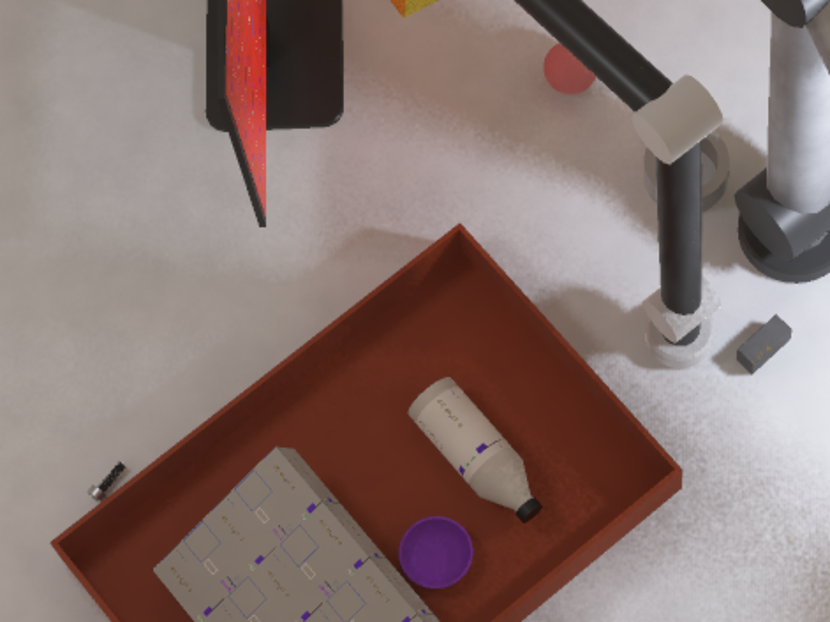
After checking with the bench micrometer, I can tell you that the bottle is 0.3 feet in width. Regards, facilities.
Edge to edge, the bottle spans 0.3 feet.
